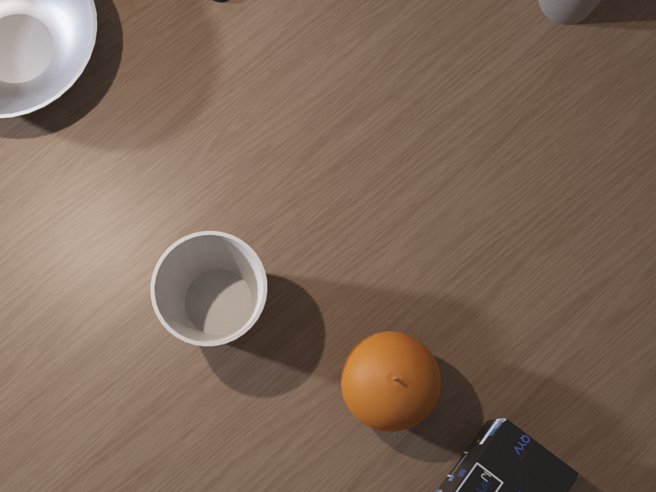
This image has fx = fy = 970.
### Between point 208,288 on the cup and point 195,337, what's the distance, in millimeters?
68 mm

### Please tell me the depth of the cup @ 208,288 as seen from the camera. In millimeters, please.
789 mm

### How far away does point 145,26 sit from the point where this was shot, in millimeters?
837 mm

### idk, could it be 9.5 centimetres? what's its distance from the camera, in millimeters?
837 mm

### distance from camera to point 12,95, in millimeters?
817 mm

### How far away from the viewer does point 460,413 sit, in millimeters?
776 mm

